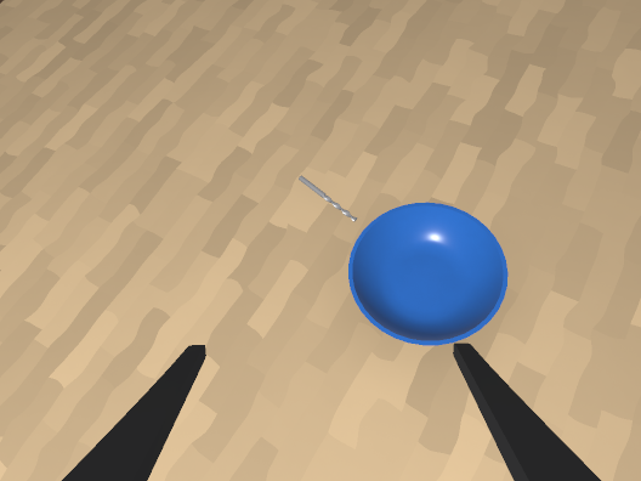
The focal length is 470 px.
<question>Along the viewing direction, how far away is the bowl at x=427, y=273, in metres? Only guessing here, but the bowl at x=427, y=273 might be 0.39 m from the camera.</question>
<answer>0.354 m.</answer>
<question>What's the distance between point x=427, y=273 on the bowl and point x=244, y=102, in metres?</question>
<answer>0.254 m.</answer>
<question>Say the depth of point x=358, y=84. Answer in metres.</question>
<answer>0.462 m.</answer>
